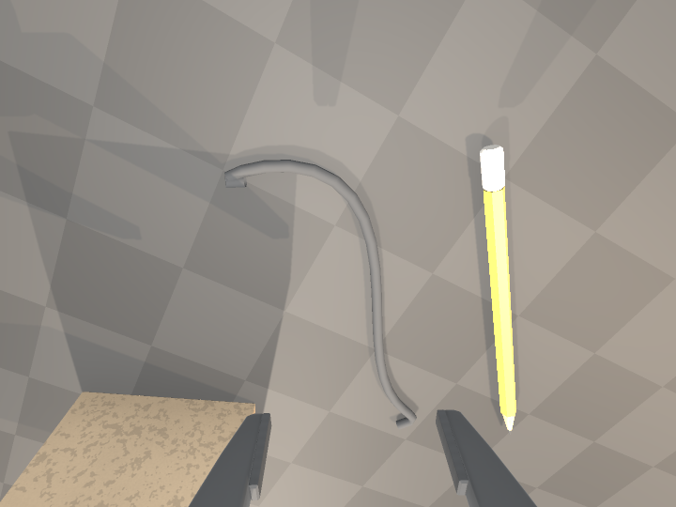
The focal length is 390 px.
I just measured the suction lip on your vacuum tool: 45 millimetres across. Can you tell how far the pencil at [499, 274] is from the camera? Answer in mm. Roughly 149 millimetres.
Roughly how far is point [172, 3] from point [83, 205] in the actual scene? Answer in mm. Roughly 77 millimetres.
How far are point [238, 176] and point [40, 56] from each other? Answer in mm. Roughly 69 millimetres.
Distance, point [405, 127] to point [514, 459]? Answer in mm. Roughly 189 millimetres.
